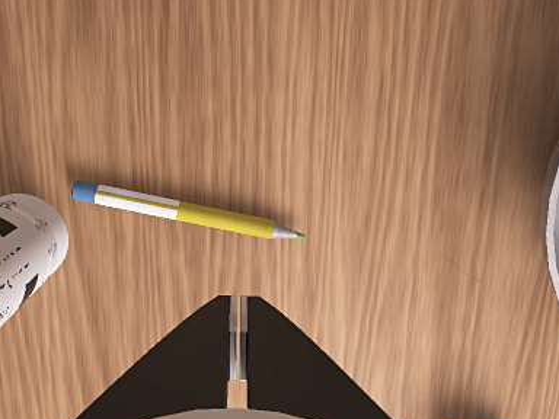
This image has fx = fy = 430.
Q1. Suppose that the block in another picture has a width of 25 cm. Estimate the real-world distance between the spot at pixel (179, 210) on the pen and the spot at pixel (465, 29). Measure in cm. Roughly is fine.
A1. about 17 cm

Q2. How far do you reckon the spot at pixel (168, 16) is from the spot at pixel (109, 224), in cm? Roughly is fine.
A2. about 11 cm

